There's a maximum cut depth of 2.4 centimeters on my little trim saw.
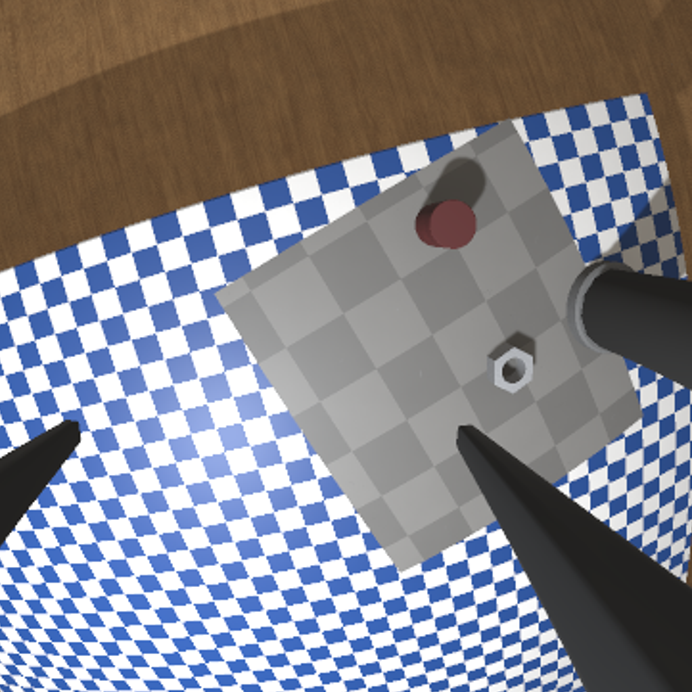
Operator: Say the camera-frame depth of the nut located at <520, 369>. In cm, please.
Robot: 46.2 centimeters
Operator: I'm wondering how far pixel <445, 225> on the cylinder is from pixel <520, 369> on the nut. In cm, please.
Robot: 16.6 centimeters
